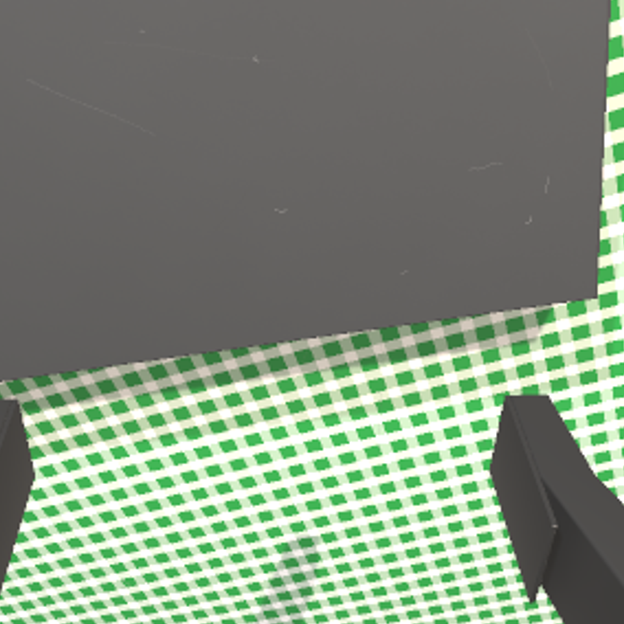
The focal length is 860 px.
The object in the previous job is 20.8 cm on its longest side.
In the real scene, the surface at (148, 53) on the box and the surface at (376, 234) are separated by 6.2 cm, point to point.
